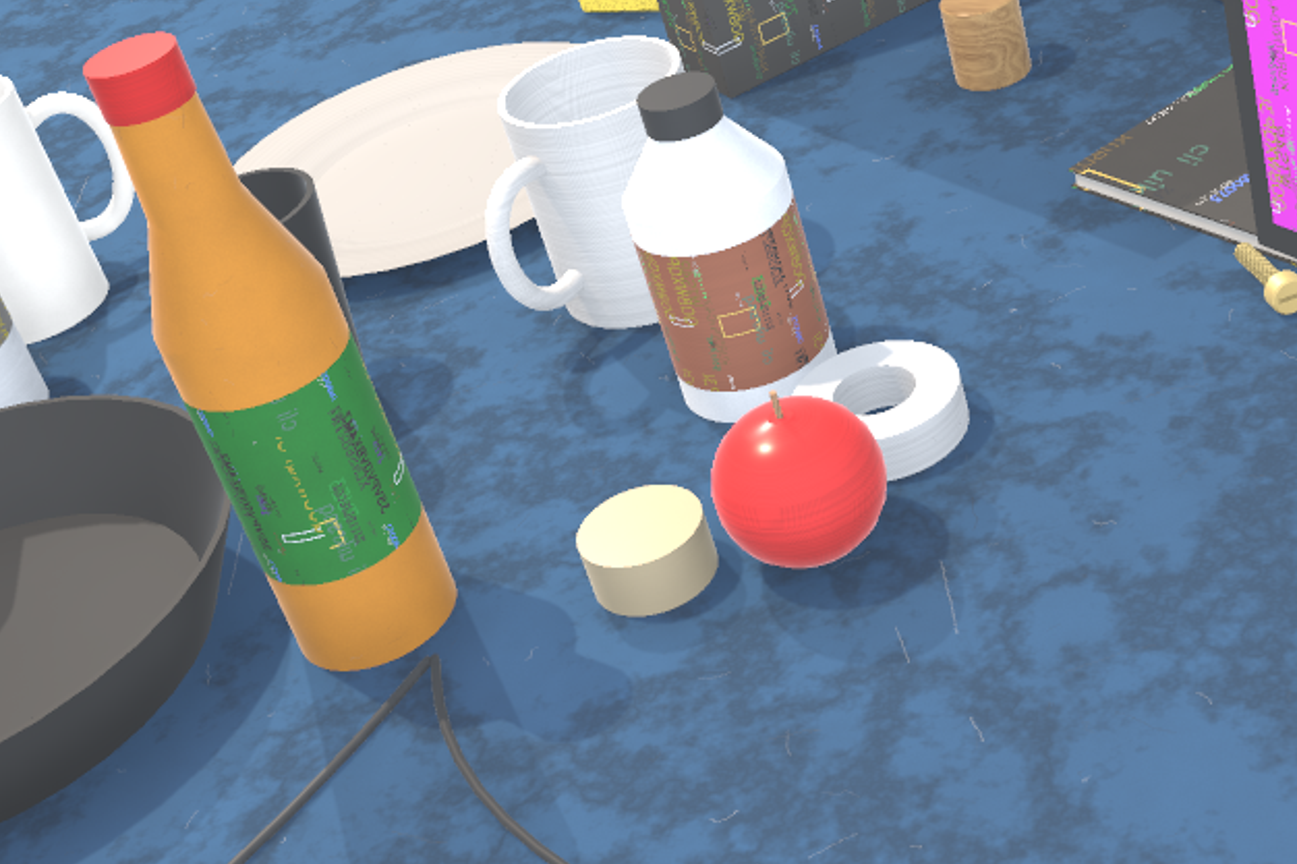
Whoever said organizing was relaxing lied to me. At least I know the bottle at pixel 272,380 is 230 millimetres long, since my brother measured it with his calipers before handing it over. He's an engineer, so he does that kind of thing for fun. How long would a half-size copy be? 115 millimetres
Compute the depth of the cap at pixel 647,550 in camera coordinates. 738 millimetres
